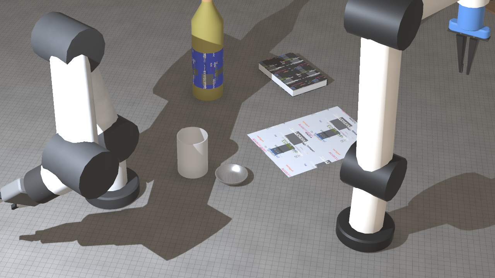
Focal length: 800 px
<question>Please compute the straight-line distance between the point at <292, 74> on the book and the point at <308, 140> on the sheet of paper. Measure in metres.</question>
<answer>0.3 meters</answer>
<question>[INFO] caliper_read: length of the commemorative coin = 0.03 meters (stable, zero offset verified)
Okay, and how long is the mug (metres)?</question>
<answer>0.13 meters</answer>
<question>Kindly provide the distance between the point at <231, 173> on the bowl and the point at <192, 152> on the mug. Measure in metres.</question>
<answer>0.12 meters</answer>
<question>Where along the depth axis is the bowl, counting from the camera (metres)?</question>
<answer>2.01 meters</answer>
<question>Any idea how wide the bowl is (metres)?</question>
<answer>0.08 meters</answer>
